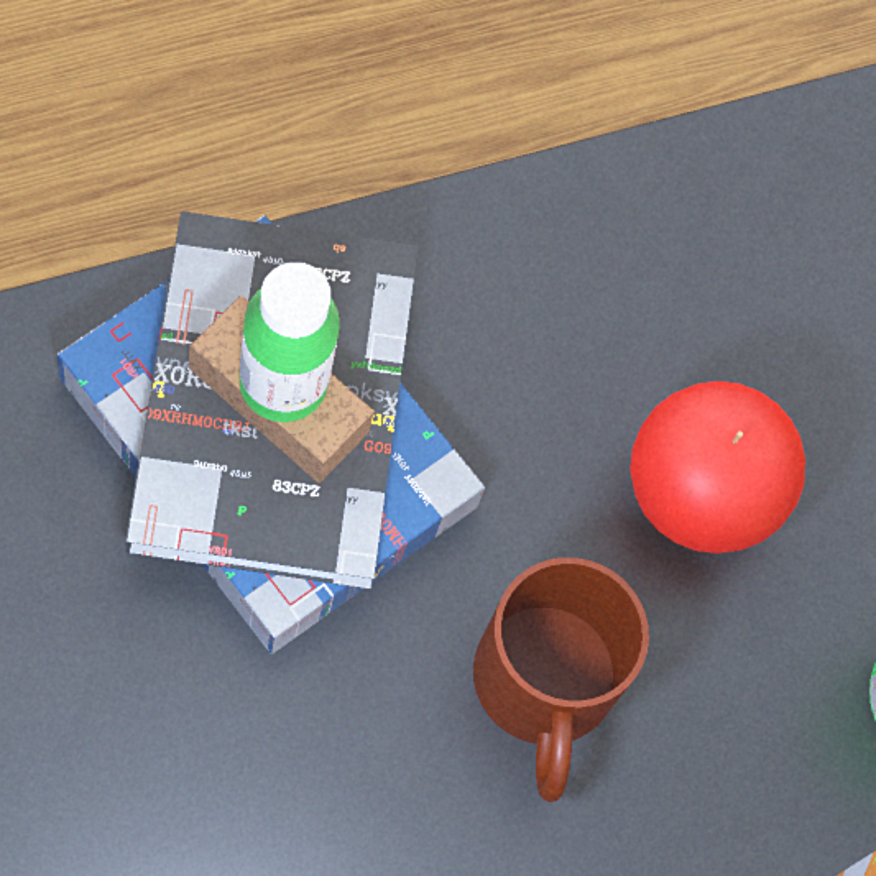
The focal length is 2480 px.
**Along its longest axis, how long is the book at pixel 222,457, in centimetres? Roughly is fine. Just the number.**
18

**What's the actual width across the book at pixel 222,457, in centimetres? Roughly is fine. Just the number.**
12

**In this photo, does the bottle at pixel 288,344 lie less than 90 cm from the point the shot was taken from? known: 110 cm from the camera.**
no

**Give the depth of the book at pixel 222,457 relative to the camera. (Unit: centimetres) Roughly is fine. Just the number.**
121

